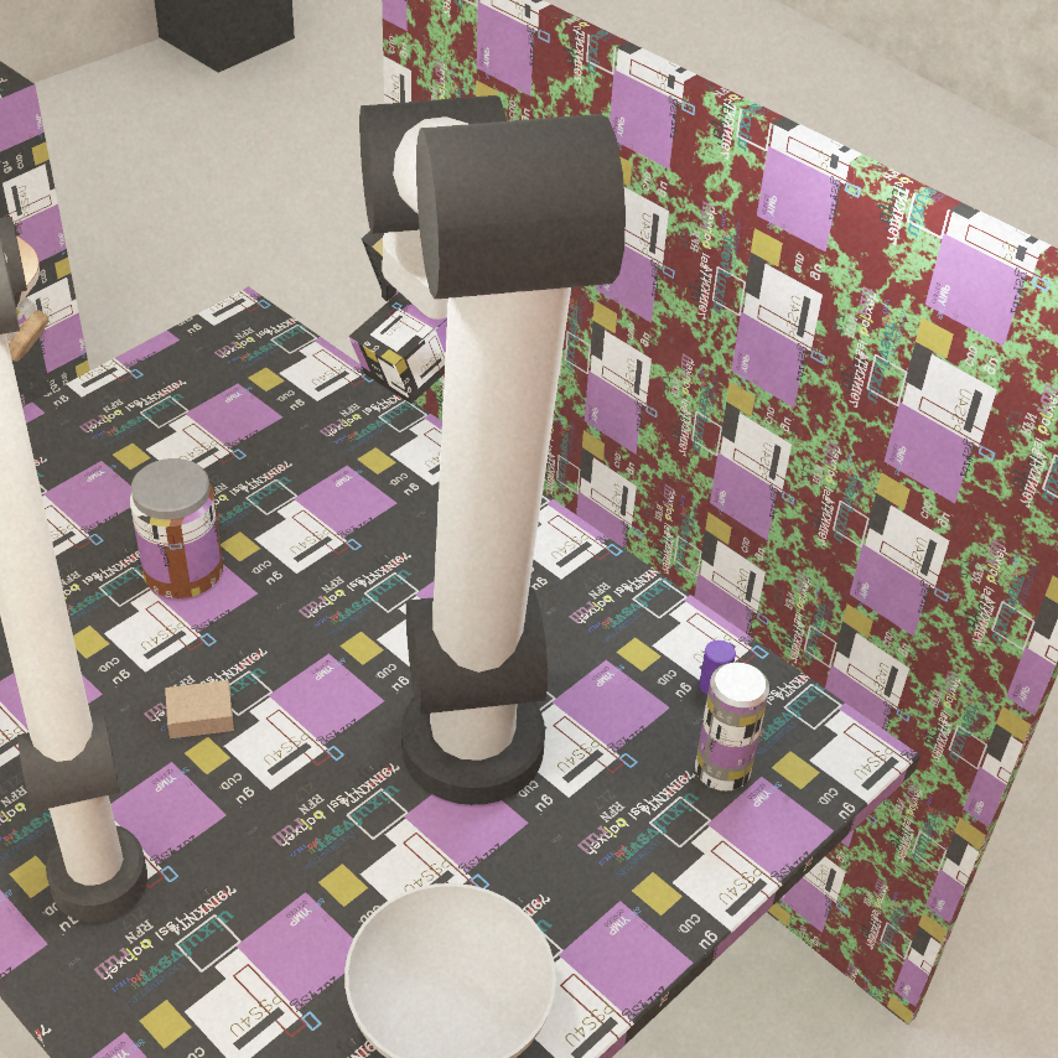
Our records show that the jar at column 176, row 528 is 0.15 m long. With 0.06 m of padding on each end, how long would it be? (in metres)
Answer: 0.27 m
